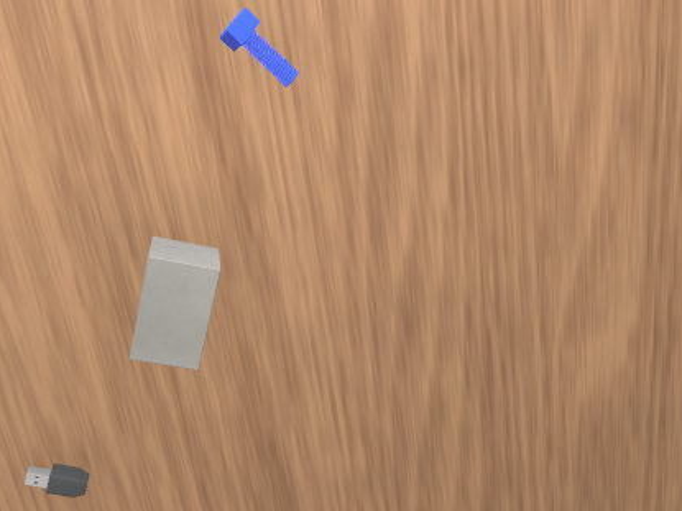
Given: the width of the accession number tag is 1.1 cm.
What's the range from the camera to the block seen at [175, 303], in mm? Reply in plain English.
Its depth is about 319 millimeters.

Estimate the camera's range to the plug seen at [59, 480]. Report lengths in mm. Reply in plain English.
Close to 358 millimeters.

